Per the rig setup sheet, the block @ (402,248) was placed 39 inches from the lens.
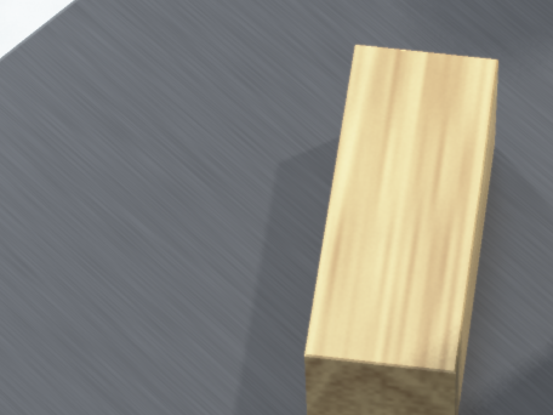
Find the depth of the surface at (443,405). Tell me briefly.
38.8 inches from the camera.
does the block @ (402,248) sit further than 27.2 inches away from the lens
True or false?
True
